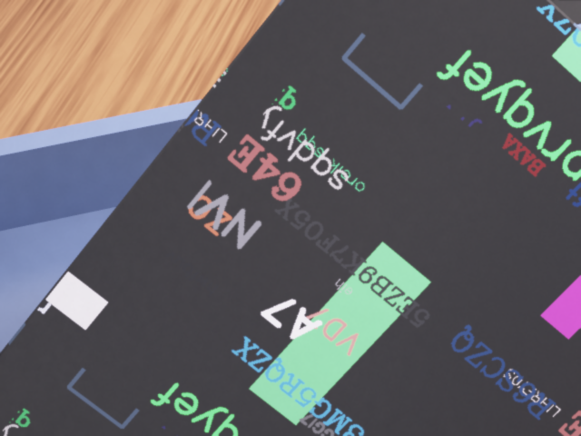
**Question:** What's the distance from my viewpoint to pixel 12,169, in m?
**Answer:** approx. 0.423 m

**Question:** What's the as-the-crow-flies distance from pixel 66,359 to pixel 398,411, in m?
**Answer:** approx. 0.104 m

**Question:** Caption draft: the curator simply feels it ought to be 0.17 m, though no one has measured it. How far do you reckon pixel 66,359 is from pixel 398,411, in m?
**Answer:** approx. 0.104 m

